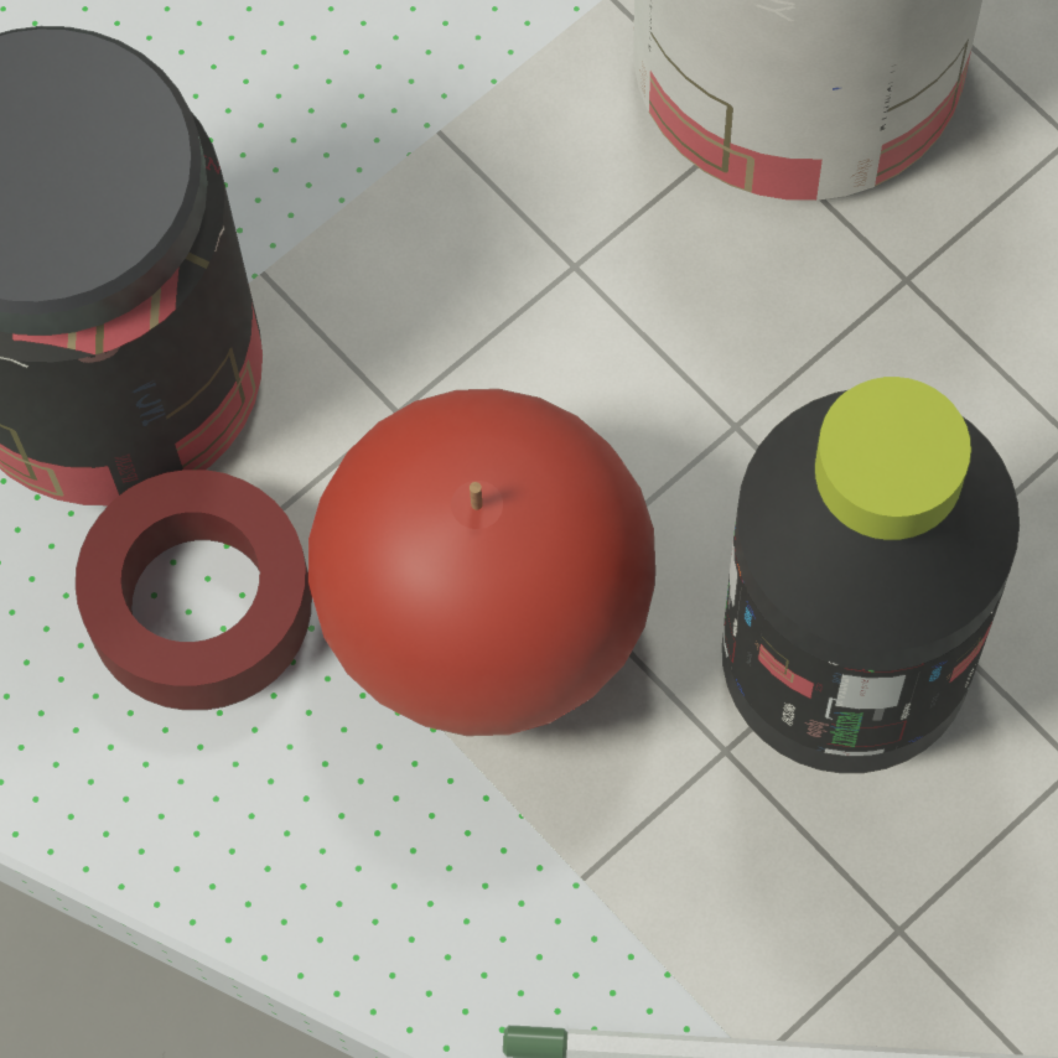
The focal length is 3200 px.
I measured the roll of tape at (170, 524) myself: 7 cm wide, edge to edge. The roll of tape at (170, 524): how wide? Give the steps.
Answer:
Actual span ≈ 7.0 cm (given)
No estimate is needed, so the answer is 7.0 cm.
